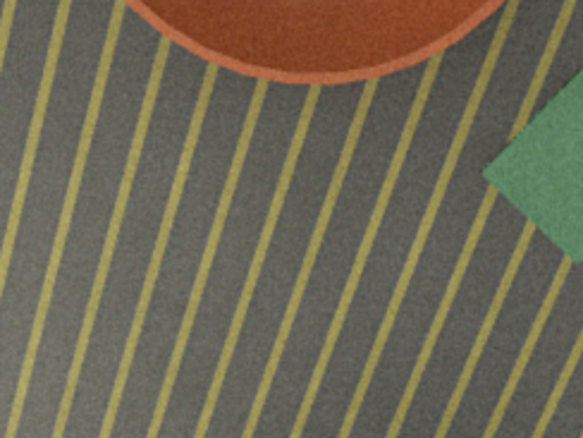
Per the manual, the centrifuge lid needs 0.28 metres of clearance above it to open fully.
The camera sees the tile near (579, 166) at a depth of 0.244 metres.
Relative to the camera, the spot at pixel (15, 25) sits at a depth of 0.269 metres.
